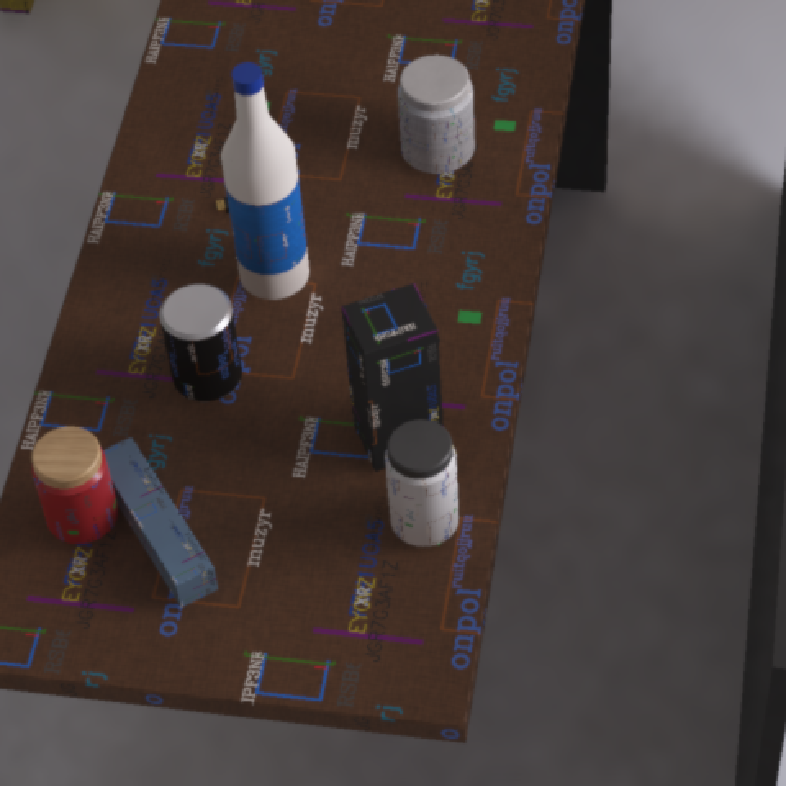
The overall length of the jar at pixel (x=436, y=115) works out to 0.4 ft.
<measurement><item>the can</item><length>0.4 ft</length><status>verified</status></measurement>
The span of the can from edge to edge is 0.2 ft.
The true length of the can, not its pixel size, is 0.4 ft.
